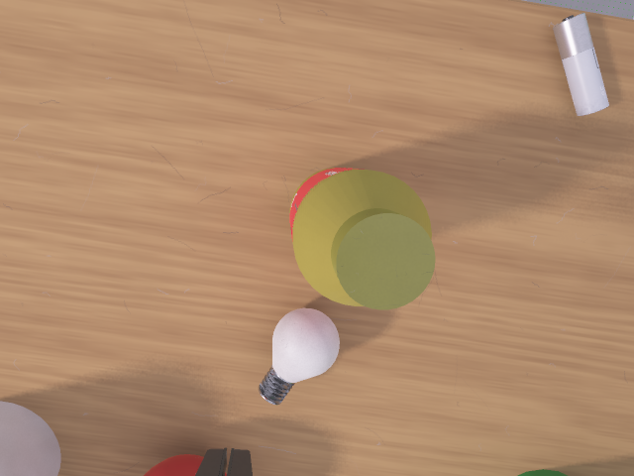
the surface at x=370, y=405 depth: 10.4 inches.
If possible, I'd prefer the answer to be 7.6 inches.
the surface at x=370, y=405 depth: 10.4 inches.
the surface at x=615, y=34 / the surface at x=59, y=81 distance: 12 inches.
